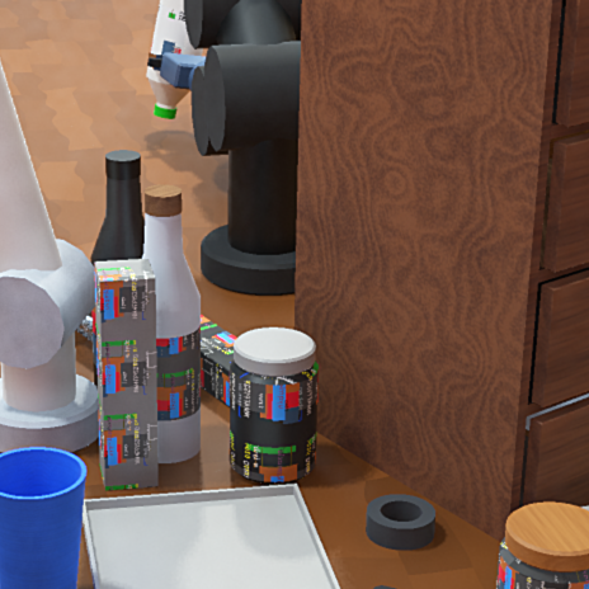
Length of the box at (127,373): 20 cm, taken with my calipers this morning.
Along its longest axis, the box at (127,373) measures 20 cm.
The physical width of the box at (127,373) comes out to 4.8 cm.
